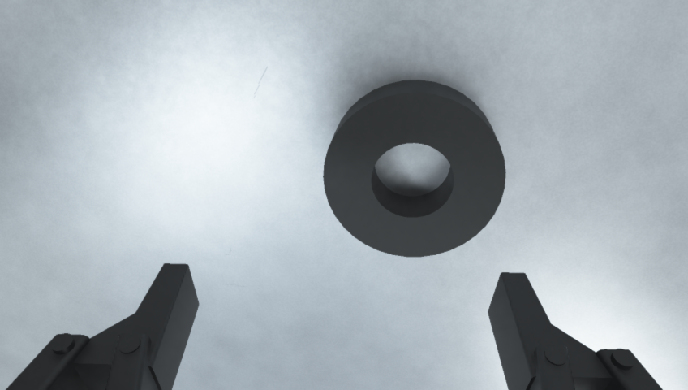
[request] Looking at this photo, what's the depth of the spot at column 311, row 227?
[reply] 22.5 centimetres
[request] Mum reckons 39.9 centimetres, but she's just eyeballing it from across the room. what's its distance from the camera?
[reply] 22.5 centimetres
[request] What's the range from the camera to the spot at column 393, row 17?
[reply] 17.9 centimetres
